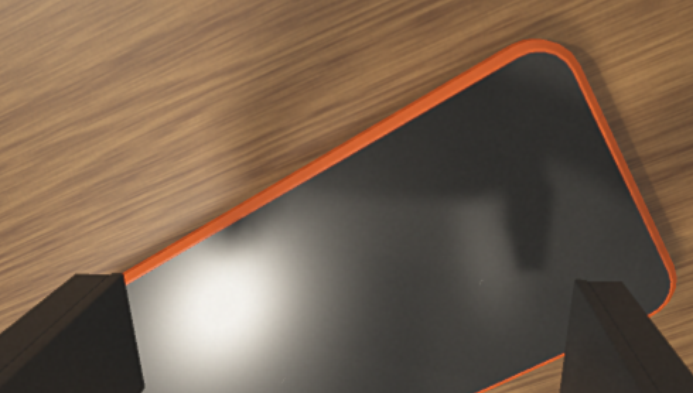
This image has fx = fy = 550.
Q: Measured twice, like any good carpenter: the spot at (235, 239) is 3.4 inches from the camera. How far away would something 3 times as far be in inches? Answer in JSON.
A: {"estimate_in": 10.2}
